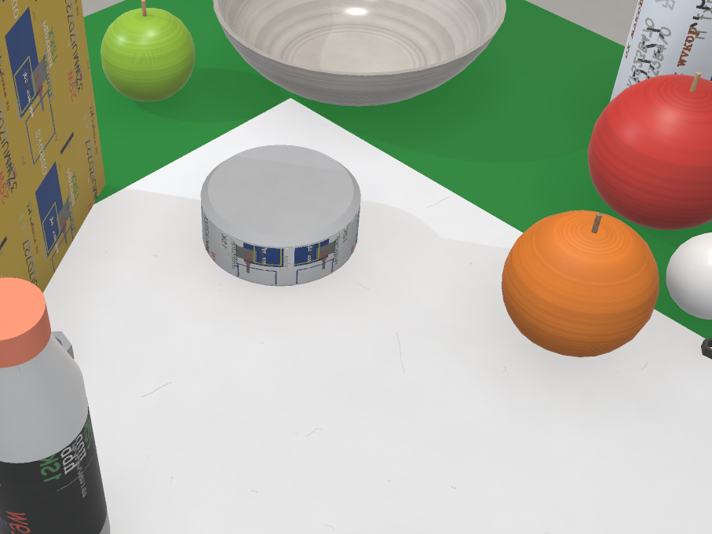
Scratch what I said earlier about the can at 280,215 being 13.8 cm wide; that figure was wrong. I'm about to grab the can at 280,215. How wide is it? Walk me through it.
Depth ≈ 53.7 cm
Edge pixels: (202, 219), (359, 211)
Apparent size = √((359 - 202)² + (219 - 211)²) = 157 px
Focal length ≈ 1040 px
Actual size = depth · apparent size / focal length = 53.7 · 157 / 1040 = 8.1 cm
